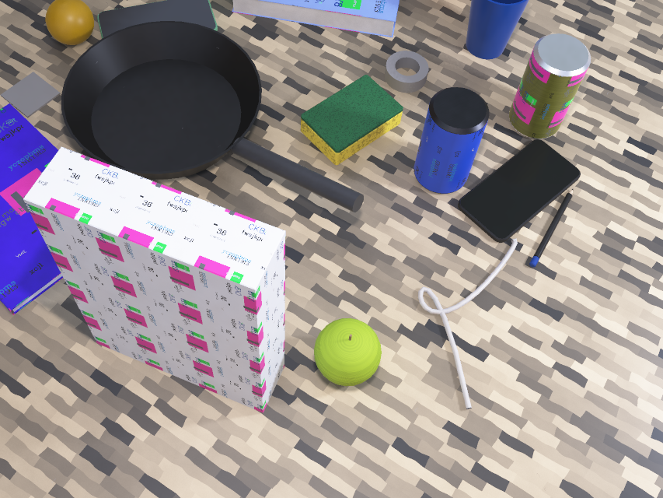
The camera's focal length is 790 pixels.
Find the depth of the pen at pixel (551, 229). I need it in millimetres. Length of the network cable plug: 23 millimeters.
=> 923 millimeters.
